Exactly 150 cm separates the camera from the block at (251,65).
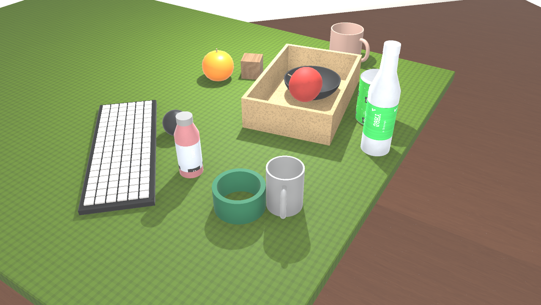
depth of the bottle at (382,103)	110 cm
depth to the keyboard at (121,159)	115 cm
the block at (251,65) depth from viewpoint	150 cm
